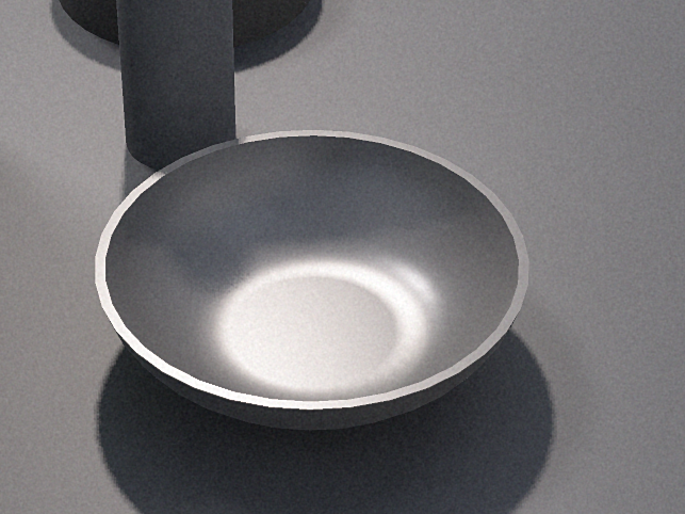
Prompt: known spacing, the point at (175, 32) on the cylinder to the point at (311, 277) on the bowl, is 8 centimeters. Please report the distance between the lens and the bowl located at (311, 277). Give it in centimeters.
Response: 61.1

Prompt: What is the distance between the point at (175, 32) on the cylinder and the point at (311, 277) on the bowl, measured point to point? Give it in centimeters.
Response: 8

